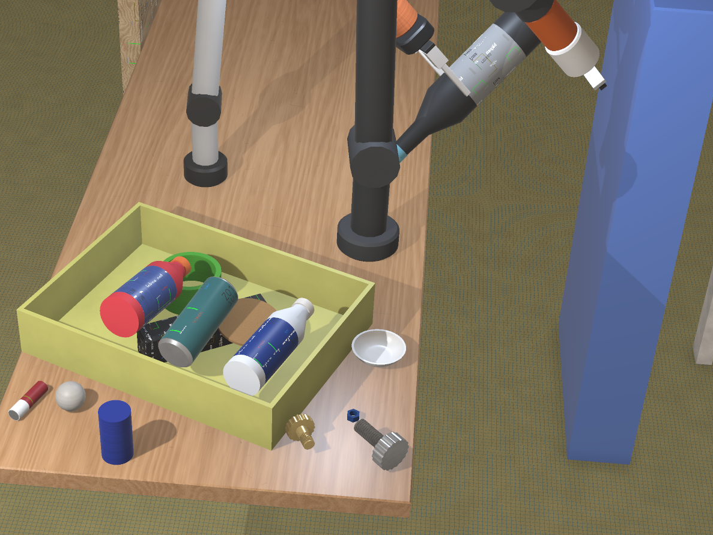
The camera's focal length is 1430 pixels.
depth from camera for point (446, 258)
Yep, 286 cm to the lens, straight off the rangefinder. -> 286 cm.
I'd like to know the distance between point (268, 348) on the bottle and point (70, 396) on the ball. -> 20 cm.
